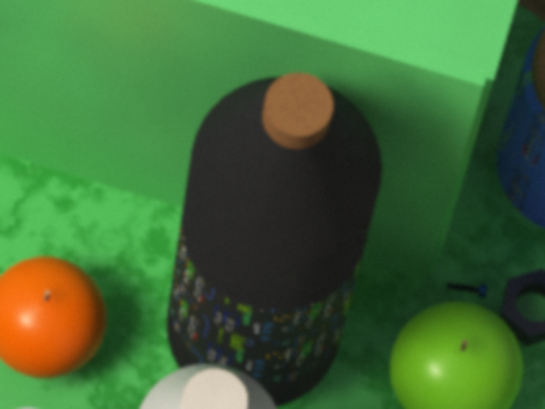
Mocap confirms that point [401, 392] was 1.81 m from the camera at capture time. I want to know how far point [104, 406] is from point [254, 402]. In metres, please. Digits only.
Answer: 0.12
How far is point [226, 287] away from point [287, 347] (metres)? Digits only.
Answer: 0.06
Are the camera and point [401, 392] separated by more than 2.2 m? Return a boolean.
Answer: False
